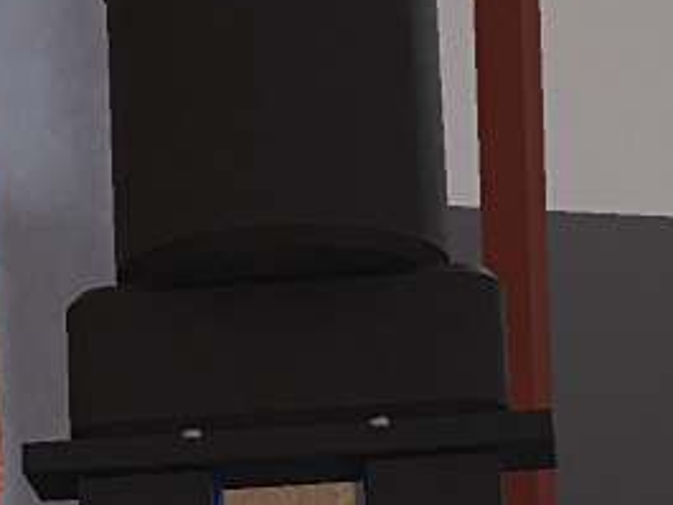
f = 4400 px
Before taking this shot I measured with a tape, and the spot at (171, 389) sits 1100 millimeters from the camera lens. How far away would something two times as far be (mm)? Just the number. 2200
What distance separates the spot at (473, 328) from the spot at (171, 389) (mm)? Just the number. 77
